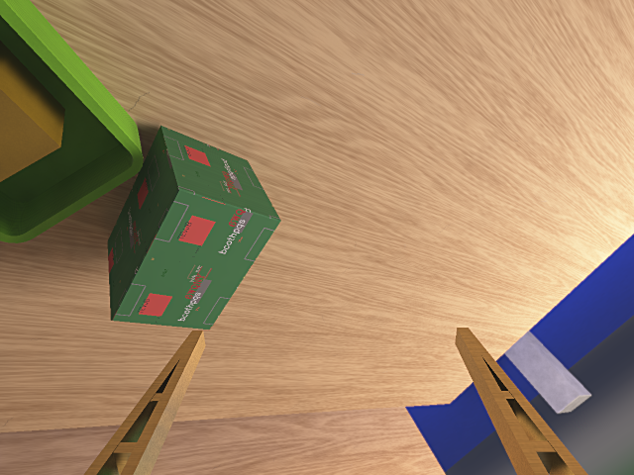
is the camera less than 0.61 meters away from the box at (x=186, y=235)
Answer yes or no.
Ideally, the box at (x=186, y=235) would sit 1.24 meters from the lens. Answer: Yes
